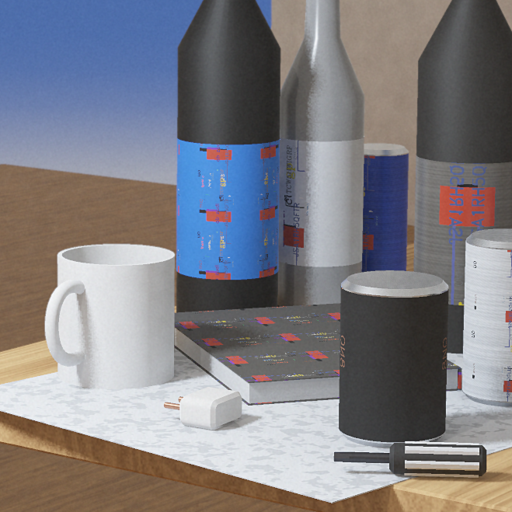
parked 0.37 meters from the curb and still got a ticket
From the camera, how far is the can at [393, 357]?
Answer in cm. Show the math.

True span ≈ 12.1 cm
Endpoints: (392, 444), (395, 270)
Apparent span = √((395 - 392)² + (444 - 270)²) = 174 px
Focal length ≈ 2250 px
Distance from the camera = focal length × true span / apparent span = 2250 × 12.1 / 174 = 156.5 cm
